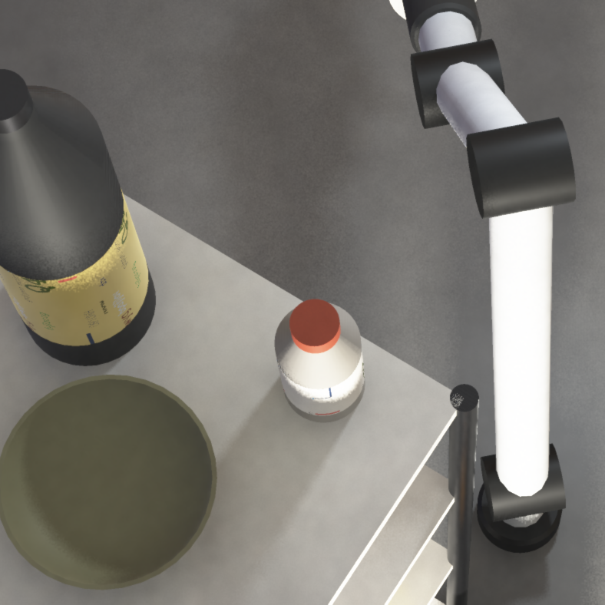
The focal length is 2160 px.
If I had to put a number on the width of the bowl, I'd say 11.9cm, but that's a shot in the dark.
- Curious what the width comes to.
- 13.7cm
